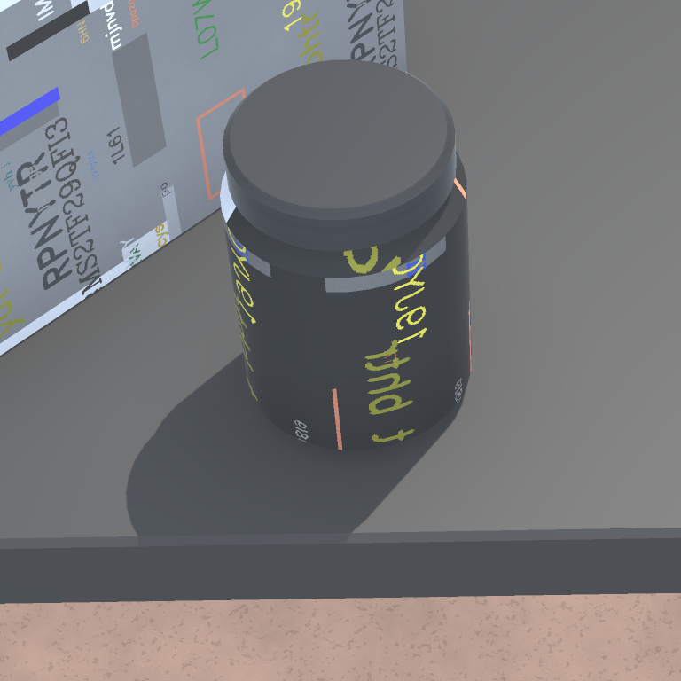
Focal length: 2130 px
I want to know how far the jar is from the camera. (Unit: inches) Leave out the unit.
21
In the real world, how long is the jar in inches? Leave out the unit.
4.2
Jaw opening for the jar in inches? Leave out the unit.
2.5
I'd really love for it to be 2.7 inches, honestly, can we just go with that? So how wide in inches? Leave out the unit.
2.5
